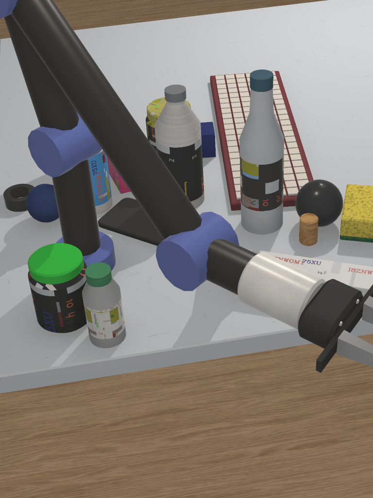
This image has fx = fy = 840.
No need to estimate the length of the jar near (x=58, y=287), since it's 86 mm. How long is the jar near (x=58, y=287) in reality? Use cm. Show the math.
True size = 8.6 cm (given)
No estimate is needed, so the answer is 8.6 cm.
